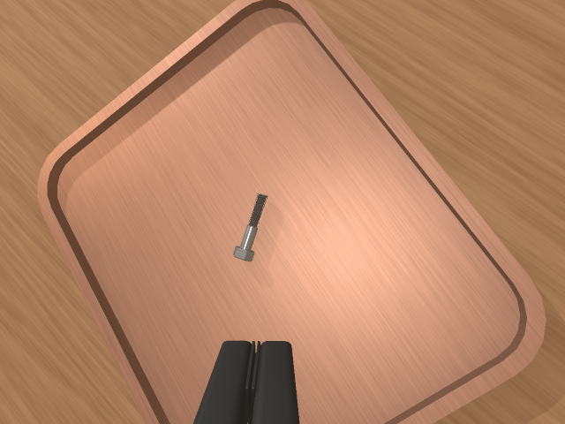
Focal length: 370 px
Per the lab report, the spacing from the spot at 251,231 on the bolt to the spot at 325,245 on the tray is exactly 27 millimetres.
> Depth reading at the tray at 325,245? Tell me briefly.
The depth is 132 millimetres.
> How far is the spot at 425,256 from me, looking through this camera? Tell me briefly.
124 millimetres.
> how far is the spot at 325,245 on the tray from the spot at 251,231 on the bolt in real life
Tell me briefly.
No need to estimate: it's 27 millimetres.
